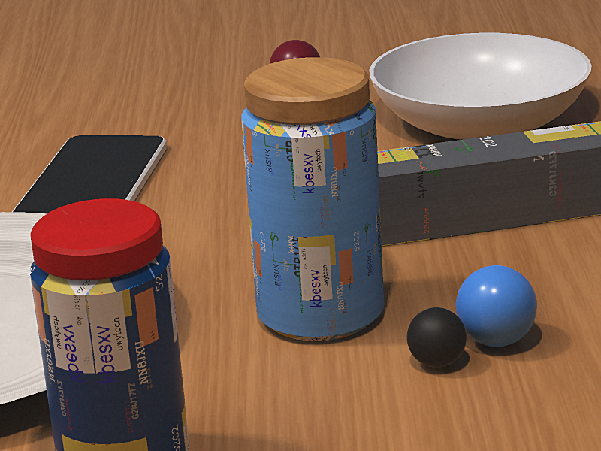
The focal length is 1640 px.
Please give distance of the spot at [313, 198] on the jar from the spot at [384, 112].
Roughly 362 mm in a straight line.

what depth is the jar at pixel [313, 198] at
It's roughly 848 mm from the lens.

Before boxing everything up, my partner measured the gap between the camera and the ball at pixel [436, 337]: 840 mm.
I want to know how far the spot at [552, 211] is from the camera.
The camera is 1008 mm from the spot at [552, 211].

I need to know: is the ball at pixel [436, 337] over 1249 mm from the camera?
Nope

